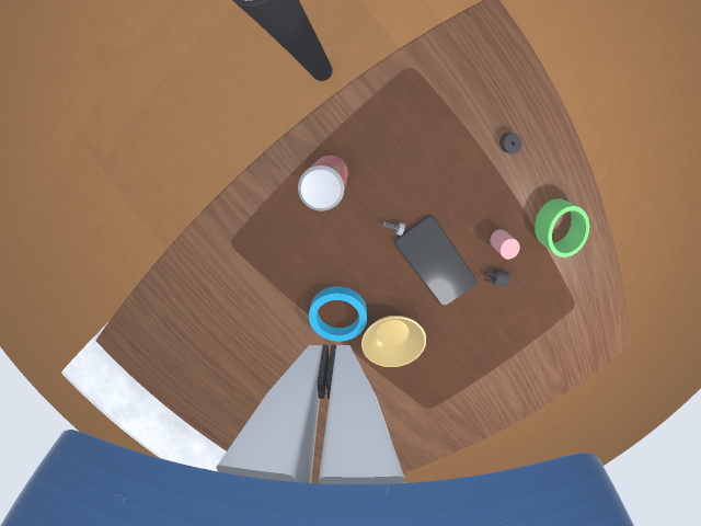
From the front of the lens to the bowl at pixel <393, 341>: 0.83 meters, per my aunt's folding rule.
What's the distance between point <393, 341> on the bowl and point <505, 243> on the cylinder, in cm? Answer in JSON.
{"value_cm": 38.3}
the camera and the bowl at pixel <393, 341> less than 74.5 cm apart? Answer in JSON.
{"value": false}
